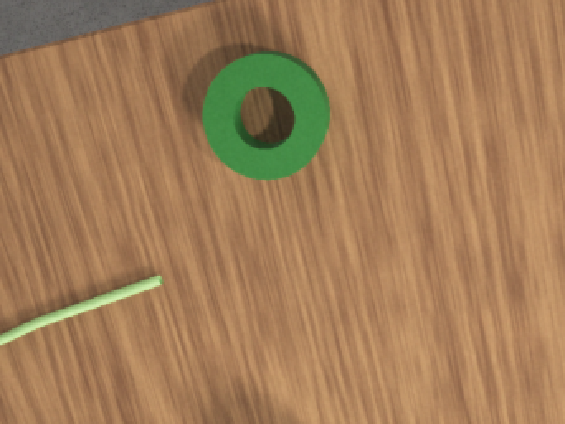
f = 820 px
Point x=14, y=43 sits 115 cm from the camera.
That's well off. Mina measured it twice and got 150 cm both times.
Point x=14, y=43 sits 150 cm from the camera.
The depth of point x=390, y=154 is 57 cm.
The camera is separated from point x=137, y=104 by 59 cm.
